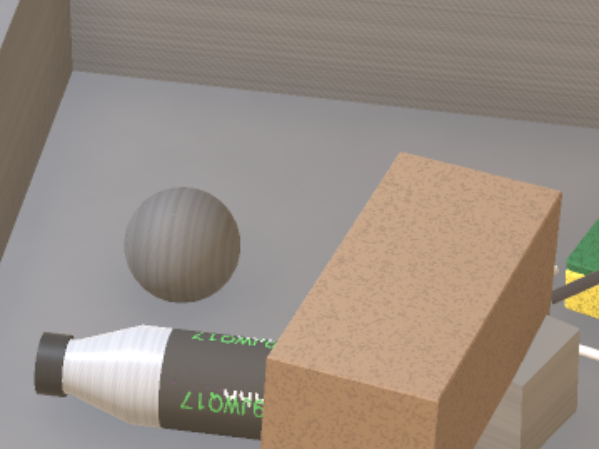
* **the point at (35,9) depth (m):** 2.5
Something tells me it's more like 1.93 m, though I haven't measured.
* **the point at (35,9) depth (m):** 2.5
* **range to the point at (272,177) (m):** 2.54
